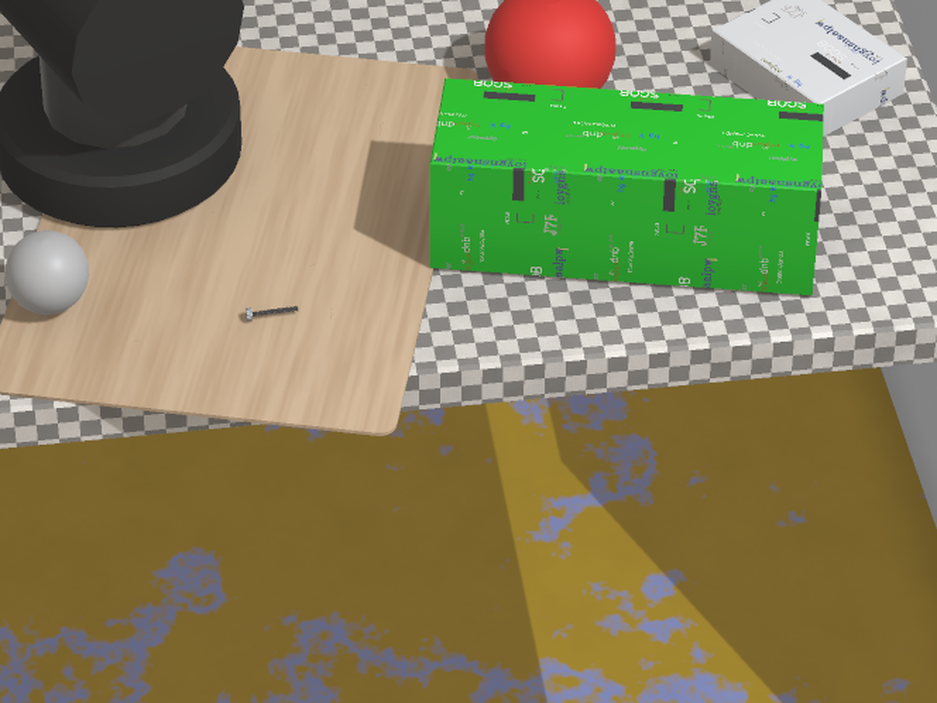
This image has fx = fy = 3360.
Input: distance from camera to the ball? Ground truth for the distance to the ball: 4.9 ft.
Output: 4.9 ft
